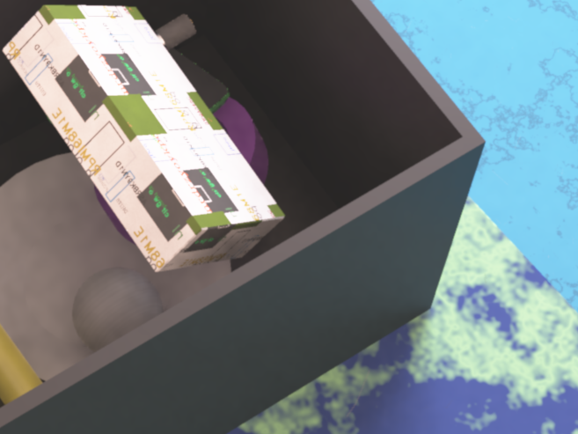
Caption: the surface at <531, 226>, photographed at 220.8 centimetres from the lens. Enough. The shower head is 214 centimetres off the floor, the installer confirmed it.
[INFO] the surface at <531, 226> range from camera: 220.8 centimetres.
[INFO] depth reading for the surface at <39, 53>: 120.4 centimetres.
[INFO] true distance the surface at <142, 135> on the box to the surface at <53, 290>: 21.4 centimetres.
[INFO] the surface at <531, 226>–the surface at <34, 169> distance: 92.7 centimetres.
